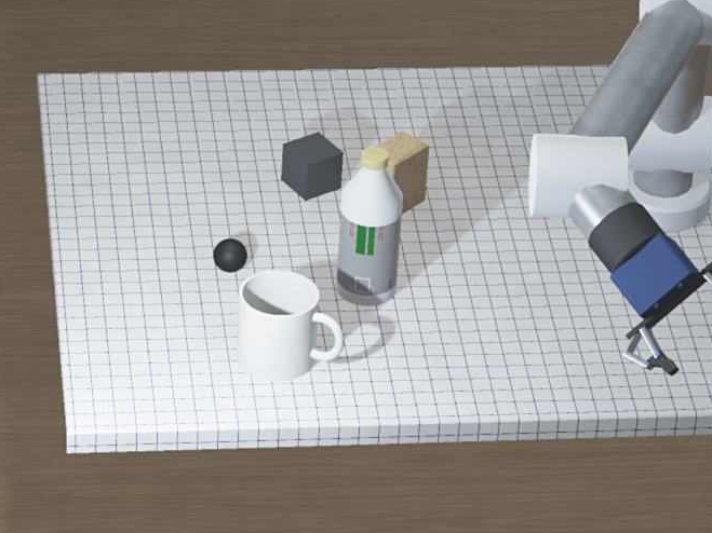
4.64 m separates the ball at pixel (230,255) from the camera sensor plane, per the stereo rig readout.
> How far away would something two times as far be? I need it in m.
9.28 m
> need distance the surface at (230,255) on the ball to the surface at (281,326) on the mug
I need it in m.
approximately 0.22 m
